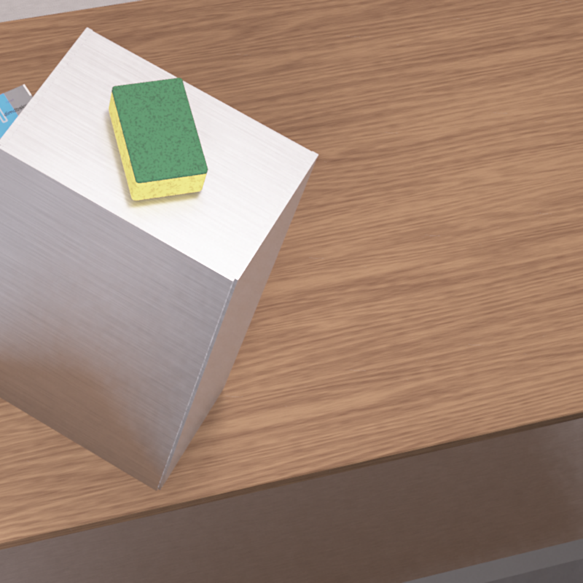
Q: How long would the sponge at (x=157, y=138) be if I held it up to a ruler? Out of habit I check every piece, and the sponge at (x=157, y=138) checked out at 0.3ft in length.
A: 0.3ft
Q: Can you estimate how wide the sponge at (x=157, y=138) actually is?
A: 0.2ft
